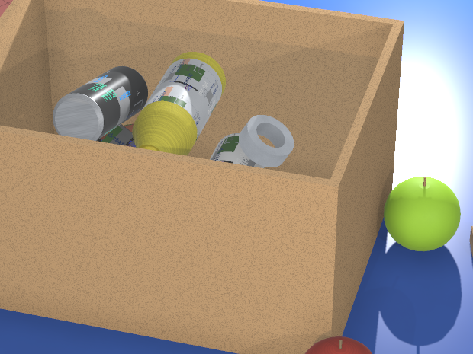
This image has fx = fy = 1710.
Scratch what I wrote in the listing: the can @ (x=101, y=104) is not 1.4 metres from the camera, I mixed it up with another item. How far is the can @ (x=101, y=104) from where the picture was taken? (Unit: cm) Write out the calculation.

True size ≈ 5.1 cm
Edge pixels: (87, 83), (114, 128)
Apparent size = √((114 − 87)² + (128 − 83)²) = 52 px
Depth = focal length × true size ÷ apparent size = 1710 × 5.1 ÷ 52 = 167.7 cm
